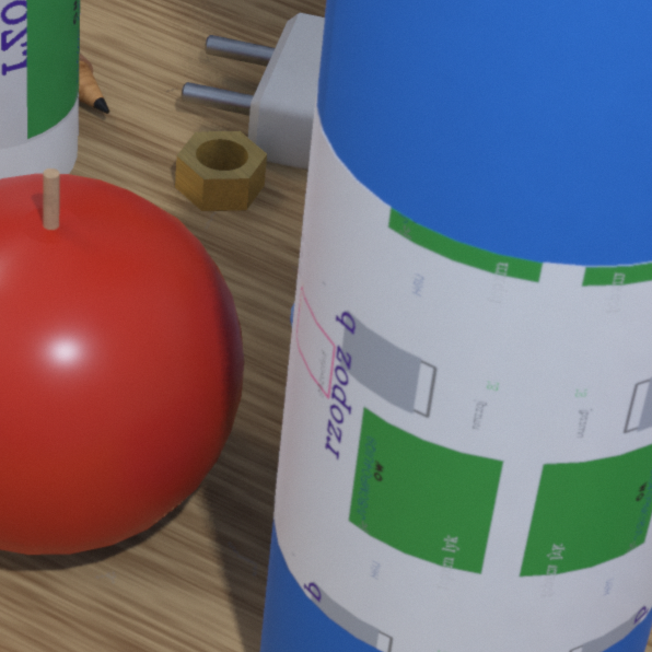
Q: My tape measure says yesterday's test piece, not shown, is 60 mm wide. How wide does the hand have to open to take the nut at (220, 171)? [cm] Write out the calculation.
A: Distance from the camera ≈ 43.1 cm
Edges: (176, 171), (265, 171)
Size in the image = 265 − 176 = 89 px
Focal length ≈ 2120 px
Physical size = distance from the camera × size in the image / focal length = 43.1 × 89 / 2120 = 1.8 cm
